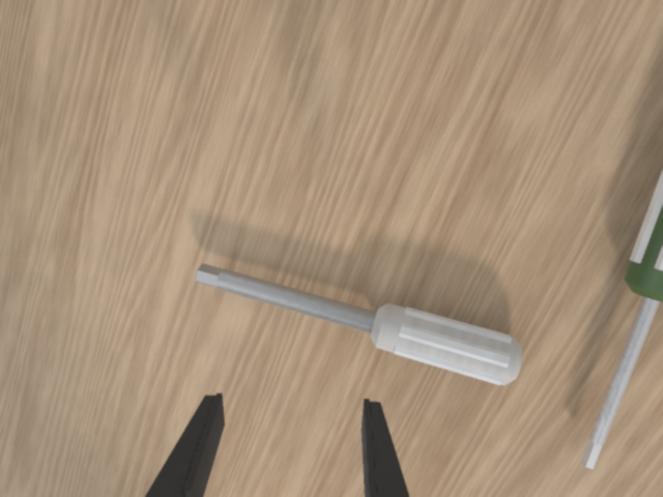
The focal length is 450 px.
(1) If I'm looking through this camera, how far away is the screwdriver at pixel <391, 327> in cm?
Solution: 16.2
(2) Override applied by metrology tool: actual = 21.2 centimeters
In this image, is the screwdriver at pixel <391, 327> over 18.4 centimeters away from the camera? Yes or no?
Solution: Yes
